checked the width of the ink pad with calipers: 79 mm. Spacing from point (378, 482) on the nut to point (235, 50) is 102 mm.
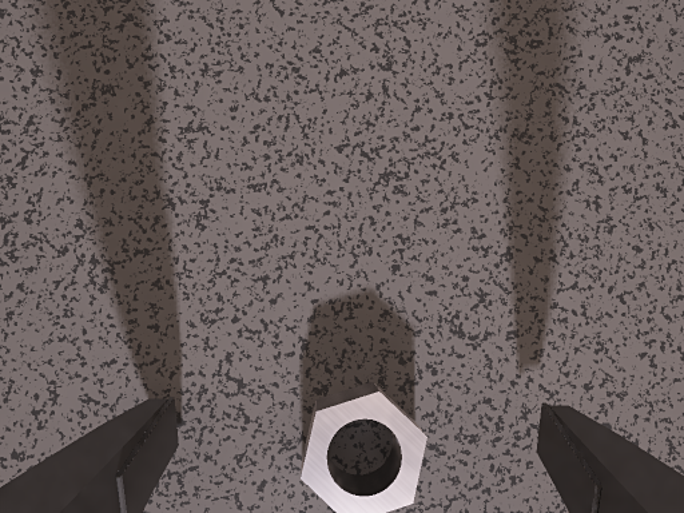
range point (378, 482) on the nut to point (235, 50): 102 mm
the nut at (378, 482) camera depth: 107 mm
